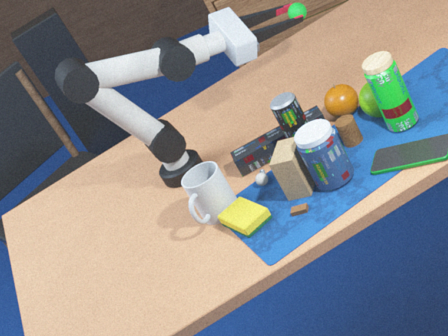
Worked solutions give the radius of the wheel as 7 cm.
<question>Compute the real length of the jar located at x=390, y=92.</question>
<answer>16 cm.</answer>
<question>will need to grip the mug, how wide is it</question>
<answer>9 cm.</answer>
